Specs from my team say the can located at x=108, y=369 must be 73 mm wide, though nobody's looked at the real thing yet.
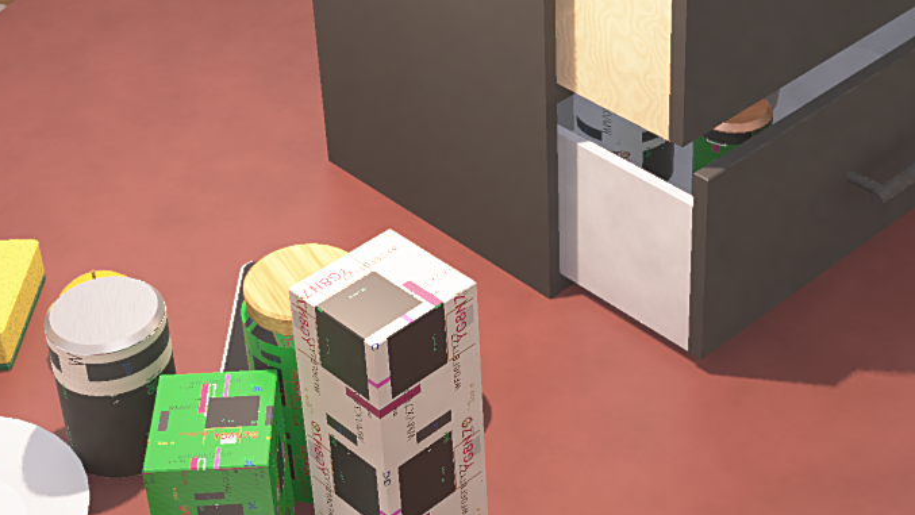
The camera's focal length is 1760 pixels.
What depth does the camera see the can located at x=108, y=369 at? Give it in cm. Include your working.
Physical size ~ 7.3 cm
Endpoints: (57, 389), (175, 365)
Size in pixels = sqrt((175 - 57)**2 + (389 - 365)**2) = 120 px
Distance from the camera = focal length * physical size / size in pixels = 1760 * 7.3 / 120 = 107.1 cm
